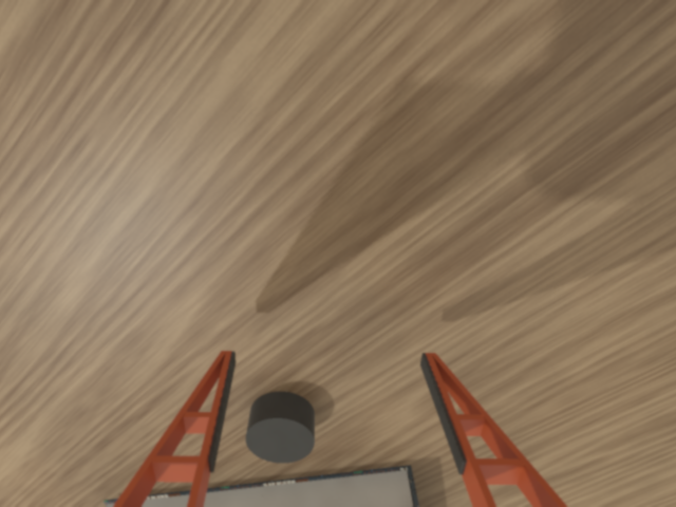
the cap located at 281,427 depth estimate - 16 centimeters
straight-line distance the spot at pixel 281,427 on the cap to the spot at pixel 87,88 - 13 centimeters
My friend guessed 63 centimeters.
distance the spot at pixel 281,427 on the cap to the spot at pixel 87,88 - 13 centimeters
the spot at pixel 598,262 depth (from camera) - 15 centimeters
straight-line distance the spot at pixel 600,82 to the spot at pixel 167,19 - 11 centimeters
